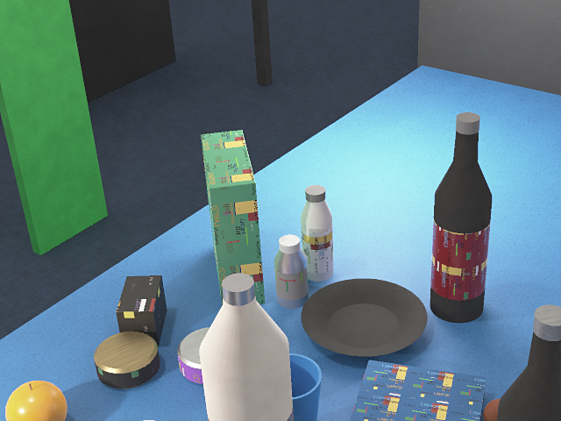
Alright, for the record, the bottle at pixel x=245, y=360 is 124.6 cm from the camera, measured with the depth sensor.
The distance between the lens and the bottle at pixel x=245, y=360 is 124.6 cm.
